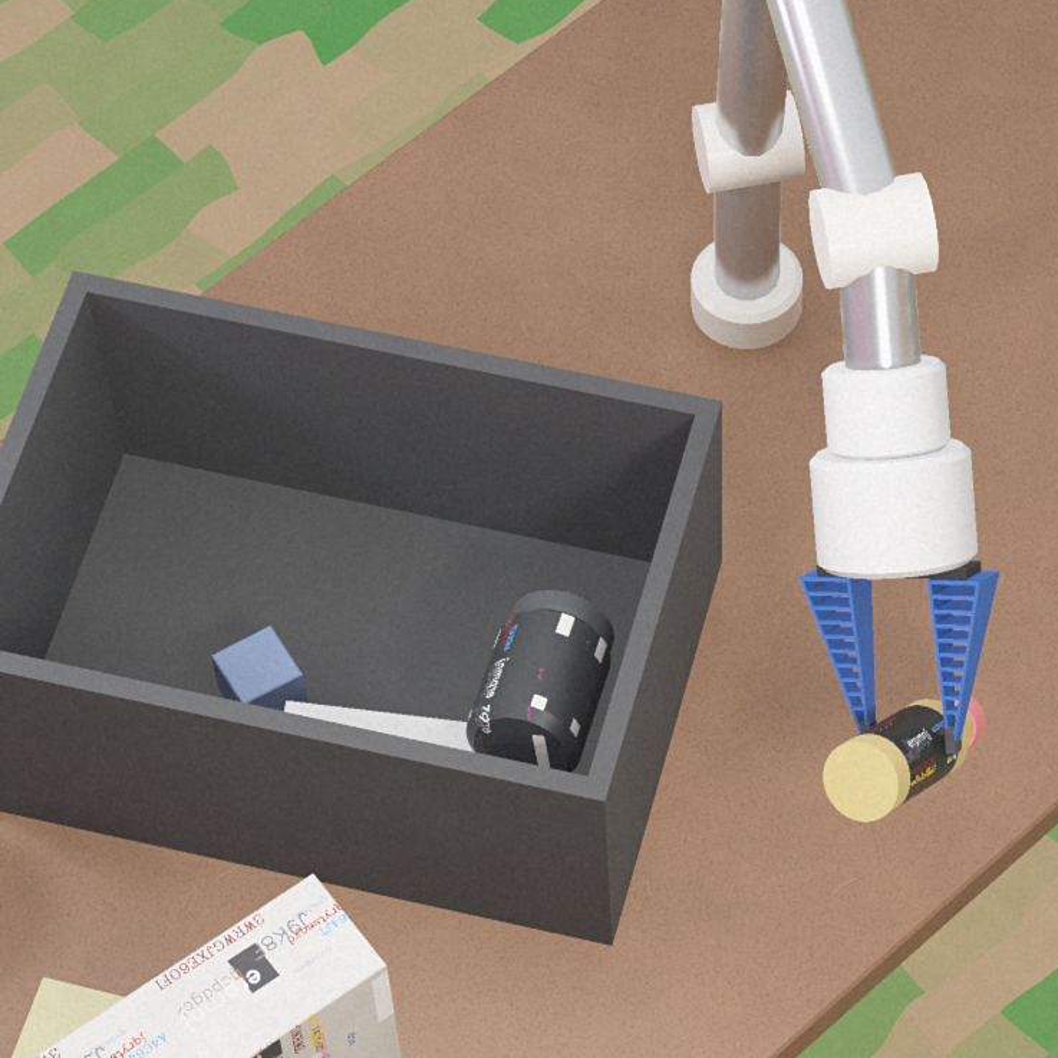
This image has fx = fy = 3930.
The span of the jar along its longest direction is 10 cm.
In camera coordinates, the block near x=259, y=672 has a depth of 224 cm.
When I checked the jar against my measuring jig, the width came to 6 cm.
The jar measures 6 cm across.
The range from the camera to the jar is 204 cm.
